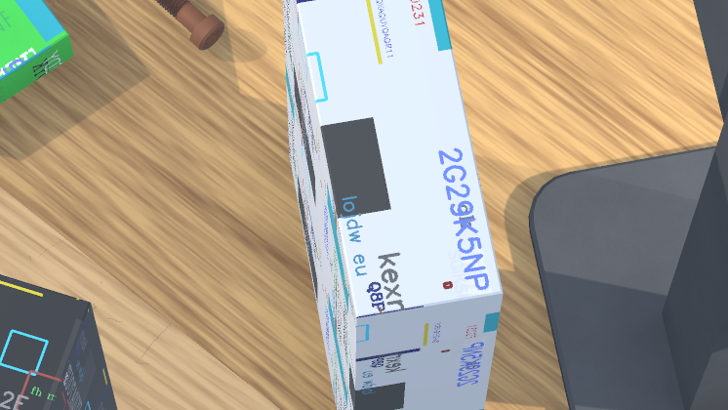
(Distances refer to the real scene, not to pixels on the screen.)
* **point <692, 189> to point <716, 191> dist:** 22 centimeters
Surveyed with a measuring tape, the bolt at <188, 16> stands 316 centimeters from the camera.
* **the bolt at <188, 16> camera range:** 316 centimeters
